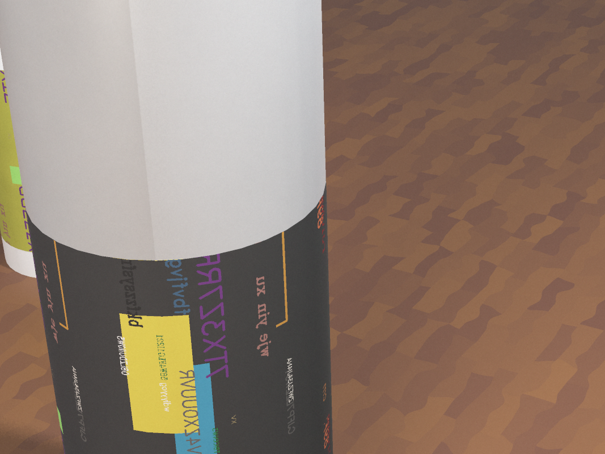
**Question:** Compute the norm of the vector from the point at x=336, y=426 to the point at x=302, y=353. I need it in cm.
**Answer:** Roughly 15.5 cm.

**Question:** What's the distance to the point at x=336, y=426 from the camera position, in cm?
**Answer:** Roughly 50.7 cm.

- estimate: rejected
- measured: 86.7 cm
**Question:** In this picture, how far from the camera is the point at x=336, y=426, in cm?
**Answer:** 86.7 cm.

